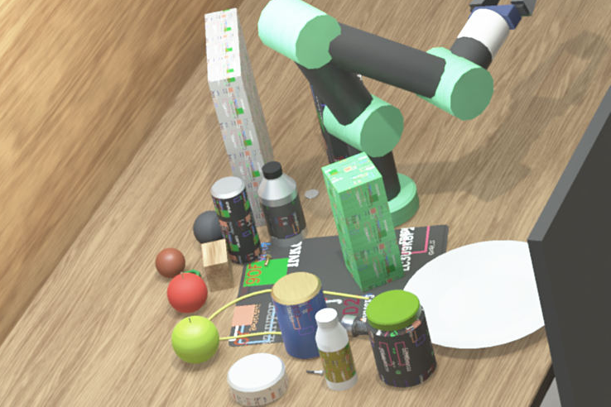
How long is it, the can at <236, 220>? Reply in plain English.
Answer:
Along its longest axis, the can at <236, 220> measures 0.14 meters.
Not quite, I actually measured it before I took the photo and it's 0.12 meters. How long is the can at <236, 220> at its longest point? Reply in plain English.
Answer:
The longest visible dimension of the can at <236, 220> is 0.12 meters.
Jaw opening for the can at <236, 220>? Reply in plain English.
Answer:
Width-wise, the can at <236, 220> comes in at 0.04 meters.
